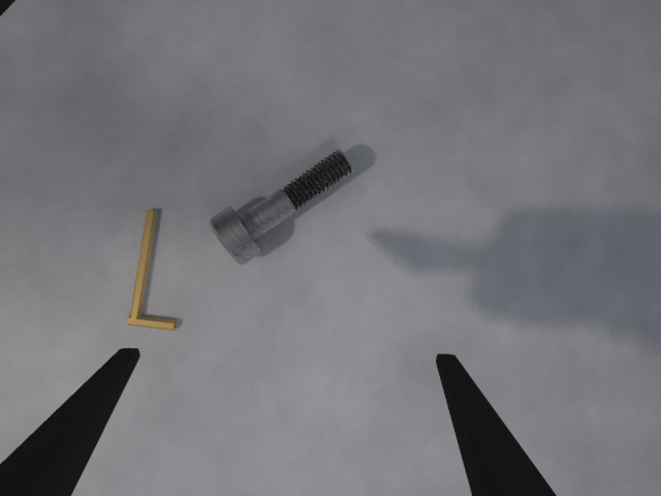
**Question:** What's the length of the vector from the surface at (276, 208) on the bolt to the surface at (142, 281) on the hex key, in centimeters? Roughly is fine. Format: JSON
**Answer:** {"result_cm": 9}

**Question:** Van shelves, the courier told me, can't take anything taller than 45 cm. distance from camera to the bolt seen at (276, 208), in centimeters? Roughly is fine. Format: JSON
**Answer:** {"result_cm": 22}

